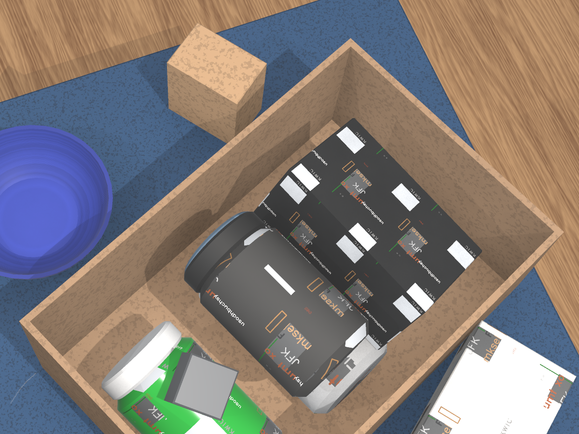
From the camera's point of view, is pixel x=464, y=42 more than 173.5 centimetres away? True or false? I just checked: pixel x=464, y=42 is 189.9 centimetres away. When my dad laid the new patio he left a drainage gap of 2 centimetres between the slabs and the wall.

True.

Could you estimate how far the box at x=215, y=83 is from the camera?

83.7 centimetres.

